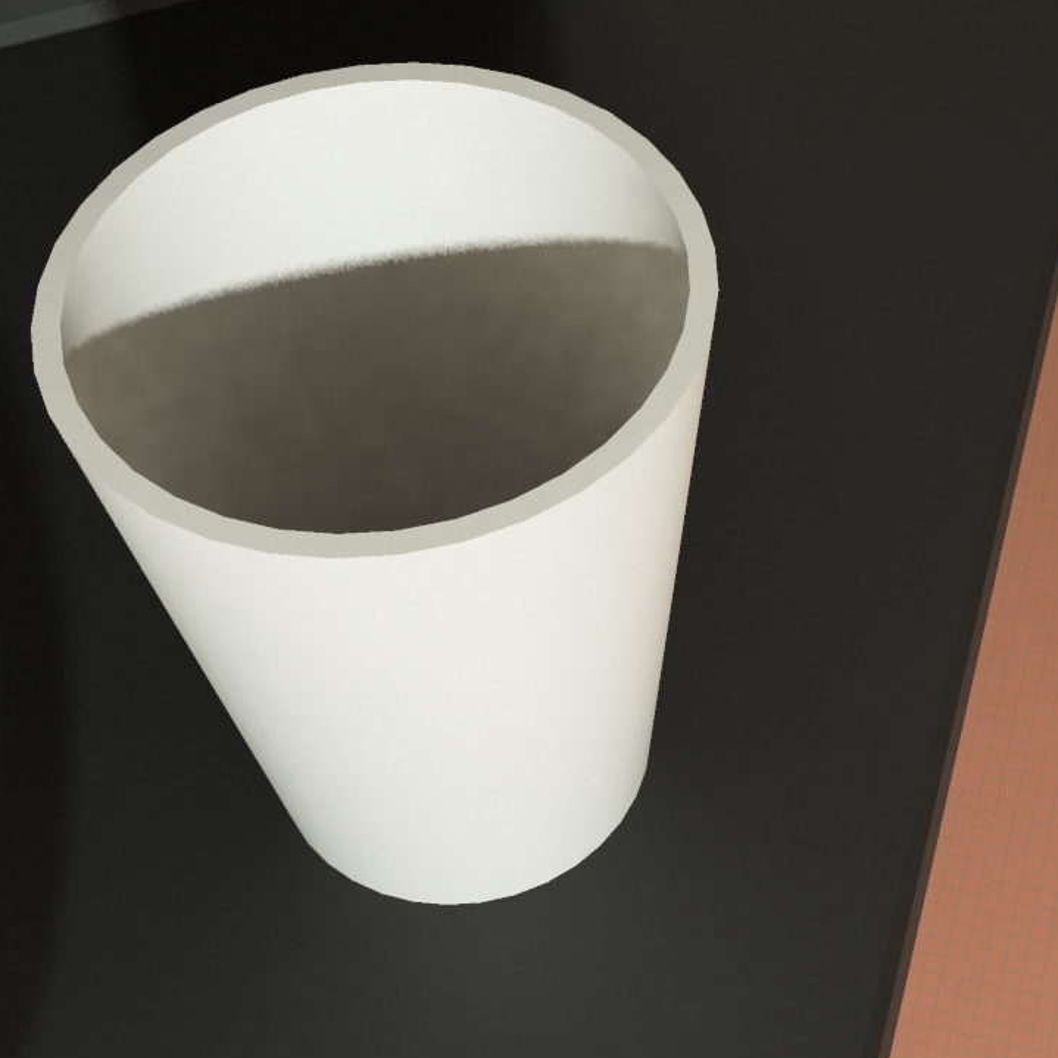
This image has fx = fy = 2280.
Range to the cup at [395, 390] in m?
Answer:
Around 0.293 m
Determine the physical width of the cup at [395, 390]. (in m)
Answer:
Around 0.068 m
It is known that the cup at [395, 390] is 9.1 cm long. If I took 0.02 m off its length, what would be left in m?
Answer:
0.071 m
